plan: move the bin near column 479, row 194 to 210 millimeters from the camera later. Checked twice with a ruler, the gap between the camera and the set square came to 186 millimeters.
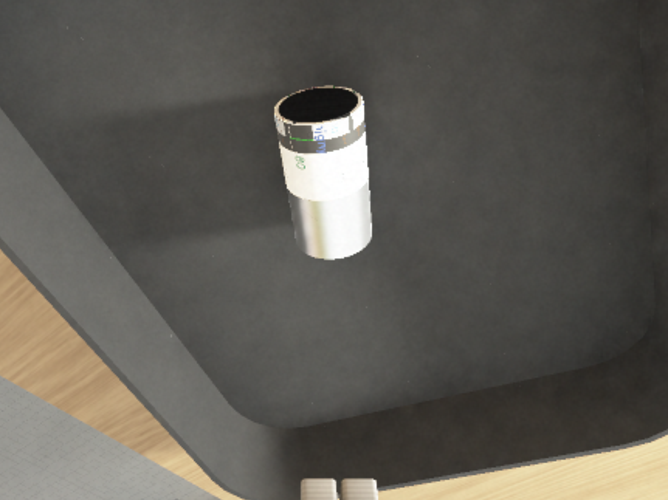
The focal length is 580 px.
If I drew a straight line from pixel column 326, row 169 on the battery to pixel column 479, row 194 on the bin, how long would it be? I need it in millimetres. Roughly 81 mm
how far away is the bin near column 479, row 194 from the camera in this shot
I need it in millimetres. Roughly 259 mm
